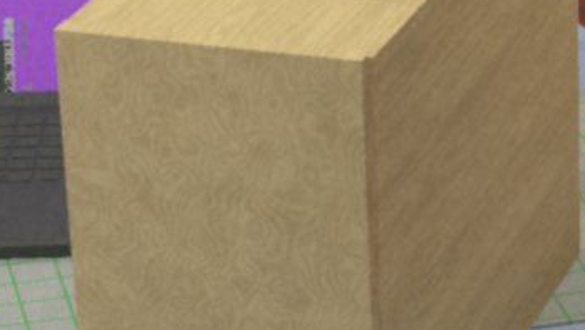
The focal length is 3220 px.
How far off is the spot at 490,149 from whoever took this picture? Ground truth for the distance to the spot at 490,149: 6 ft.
Relative to the camera, the spot at 490,149 sits at a depth of 6 ft.
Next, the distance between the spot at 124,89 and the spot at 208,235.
The spot at 124,89 and the spot at 208,235 are 0.3 ft apart.
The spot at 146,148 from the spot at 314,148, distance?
As the crow flies, the spot at 146,148 to the spot at 314,148 is 0.3 ft.
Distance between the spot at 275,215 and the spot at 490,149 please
Between the spot at 275,215 and the spot at 490,149, the distance is 0.7 ft.
